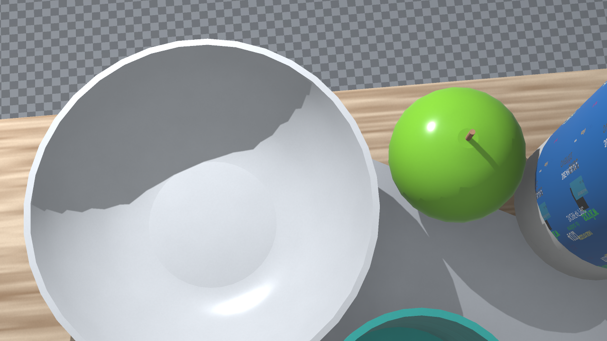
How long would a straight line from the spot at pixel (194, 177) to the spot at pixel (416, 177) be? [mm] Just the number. 115
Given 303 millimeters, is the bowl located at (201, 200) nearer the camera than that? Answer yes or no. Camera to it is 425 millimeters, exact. no
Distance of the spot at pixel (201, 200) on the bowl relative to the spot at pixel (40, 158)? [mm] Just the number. 82
